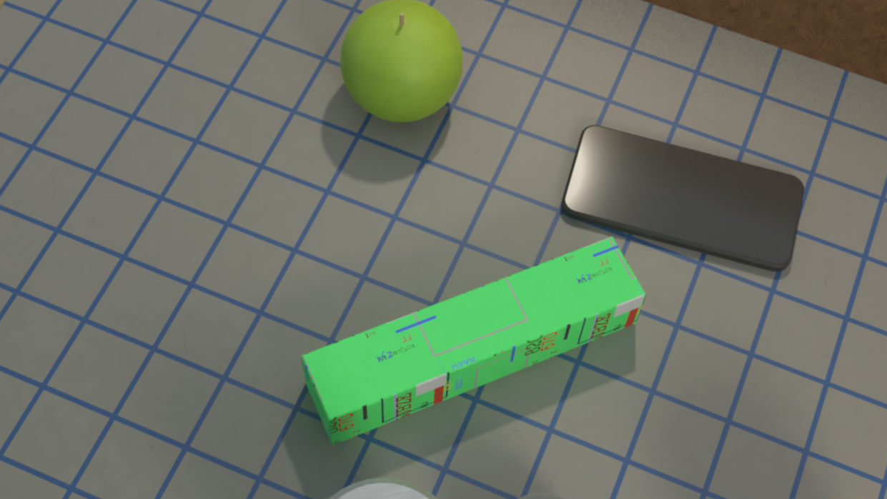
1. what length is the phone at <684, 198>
6 inches
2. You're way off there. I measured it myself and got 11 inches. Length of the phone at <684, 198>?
11 inches
